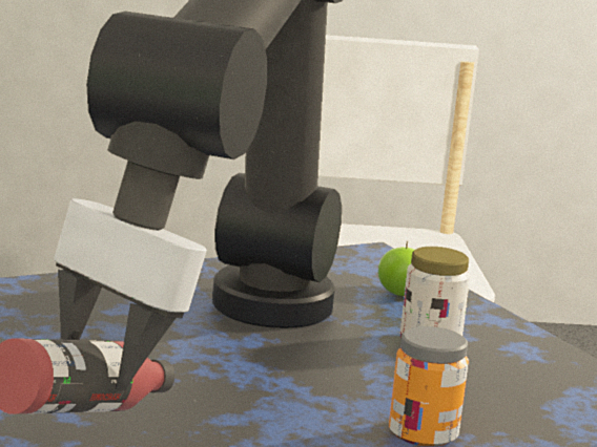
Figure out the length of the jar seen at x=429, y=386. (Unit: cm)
11.2cm, roughly.
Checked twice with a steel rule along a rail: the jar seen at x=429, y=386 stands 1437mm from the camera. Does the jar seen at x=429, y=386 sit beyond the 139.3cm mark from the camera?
Yes.
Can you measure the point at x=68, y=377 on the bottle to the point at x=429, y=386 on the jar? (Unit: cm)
38.1cm
